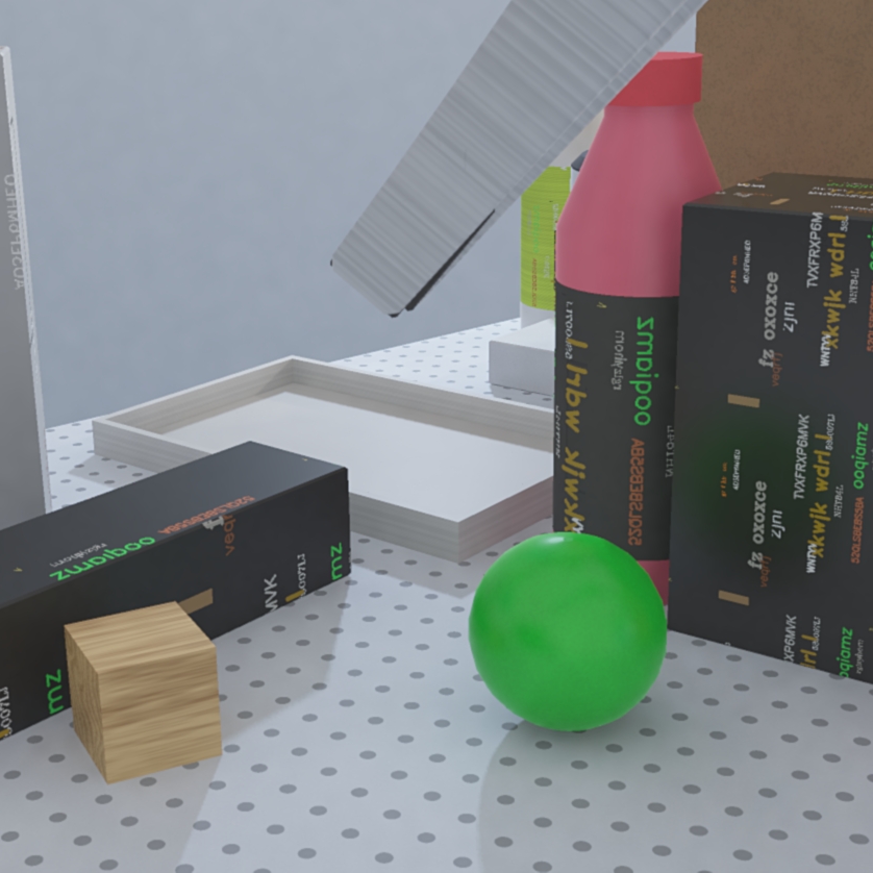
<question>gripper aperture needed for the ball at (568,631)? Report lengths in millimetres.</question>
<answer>49</answer>
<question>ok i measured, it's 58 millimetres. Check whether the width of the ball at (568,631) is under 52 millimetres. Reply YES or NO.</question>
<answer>NO</answer>
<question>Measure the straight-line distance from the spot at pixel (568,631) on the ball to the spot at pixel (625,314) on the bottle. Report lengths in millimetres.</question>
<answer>133</answer>
